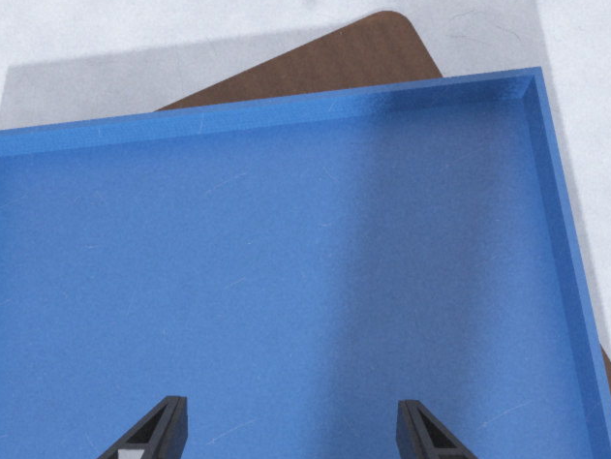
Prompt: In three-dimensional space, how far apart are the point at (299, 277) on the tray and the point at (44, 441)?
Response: Around 15.3 cm.

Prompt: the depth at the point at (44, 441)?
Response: Around 27.8 cm.

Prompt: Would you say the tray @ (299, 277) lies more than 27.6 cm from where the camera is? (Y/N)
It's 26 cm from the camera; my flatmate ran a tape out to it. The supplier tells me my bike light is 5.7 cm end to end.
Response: N.

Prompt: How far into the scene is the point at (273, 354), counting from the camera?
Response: Around 25.2 cm.

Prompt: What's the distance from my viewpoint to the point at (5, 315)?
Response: Around 27.2 cm.

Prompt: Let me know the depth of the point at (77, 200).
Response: Around 28.5 cm.

